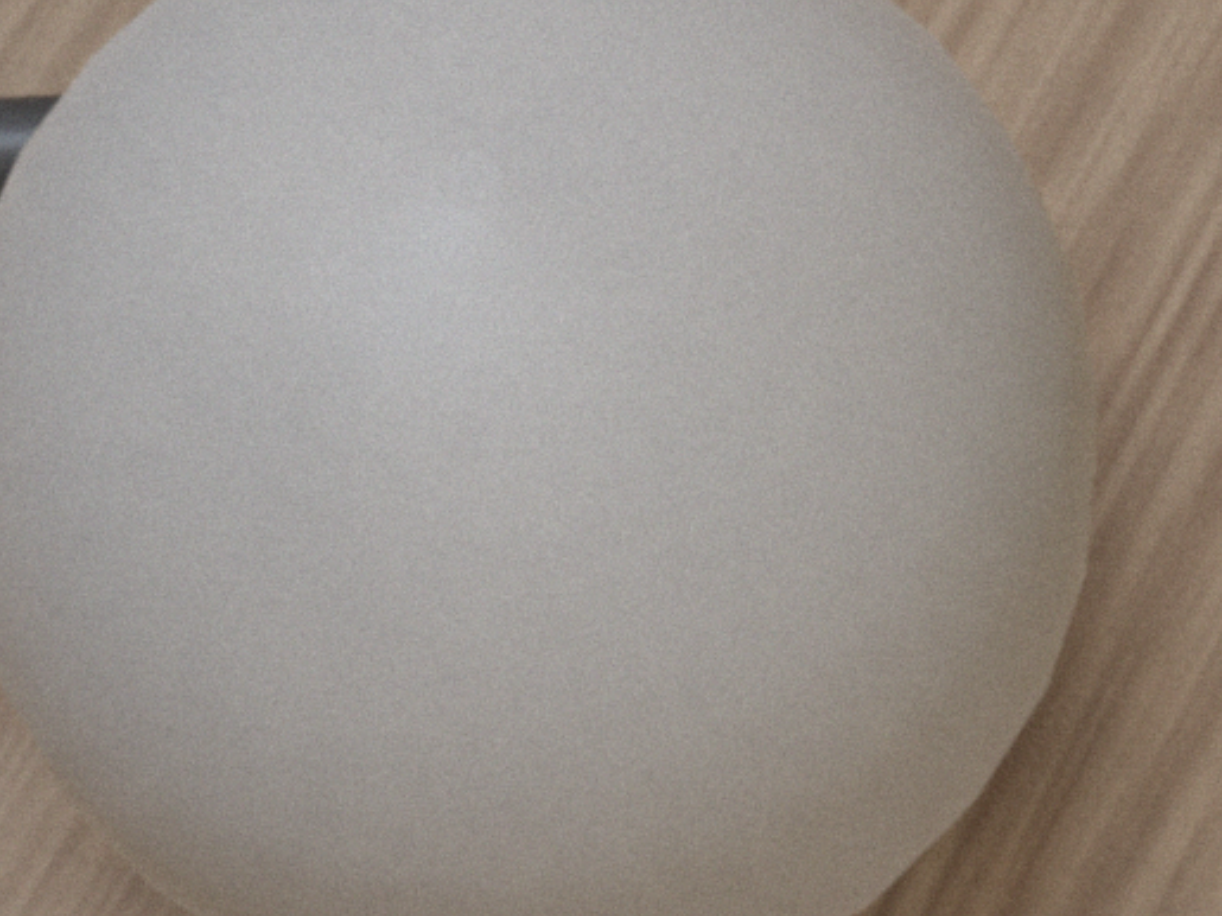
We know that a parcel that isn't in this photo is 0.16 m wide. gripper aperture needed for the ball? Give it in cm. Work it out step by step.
Depth ≈ 31.4 cm
Edge pixels: (114, 847), (929, 32)
Size in pixels = √((929 − 114)² + (847 − 32)²) = 1153 px
Focal length ≈ 5210 px
Physical size = depth × size in pixels / focal length = 31.4 × 1153 / 5210 = 6.9 cm
